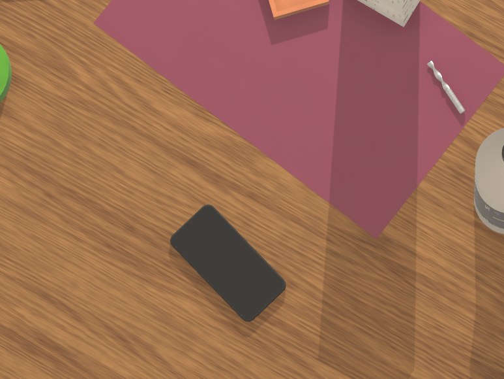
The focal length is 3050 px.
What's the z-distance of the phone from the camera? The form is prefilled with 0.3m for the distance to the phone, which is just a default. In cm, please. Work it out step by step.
Real size ≈ 14.1 cm
Opposite edges: (188, 221), (268, 304)
Apparent size = √((268 − 188)² + (304 − 221)²) = 115 px
Distance from the camera = focal length × real size / apparent size = 3050 × 14.1 / 115 = 374.0 cm
